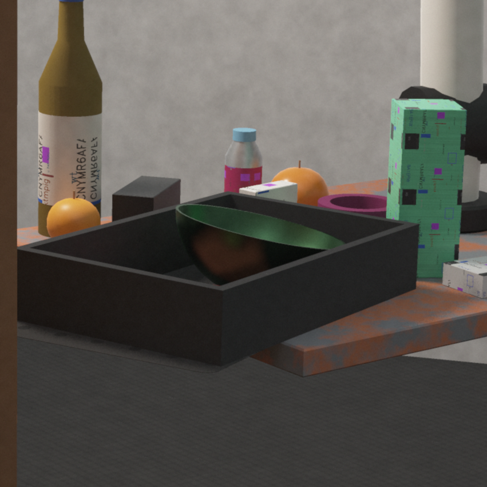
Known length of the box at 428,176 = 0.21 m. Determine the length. 0.21 m
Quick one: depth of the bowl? approx. 2 m
